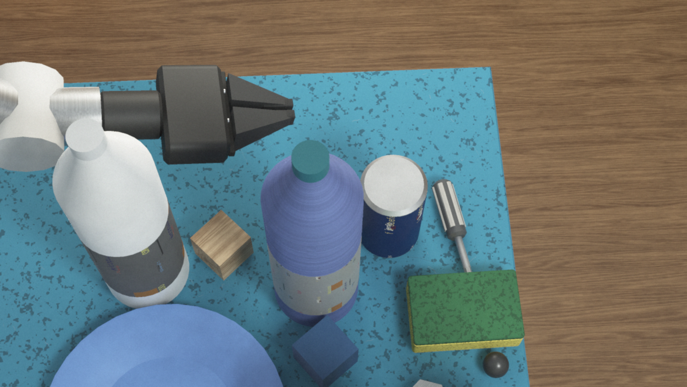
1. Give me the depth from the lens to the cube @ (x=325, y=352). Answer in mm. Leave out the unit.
1043
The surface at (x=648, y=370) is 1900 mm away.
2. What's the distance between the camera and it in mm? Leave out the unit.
1900
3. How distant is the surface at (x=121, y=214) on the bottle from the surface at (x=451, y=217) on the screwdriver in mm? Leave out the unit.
377
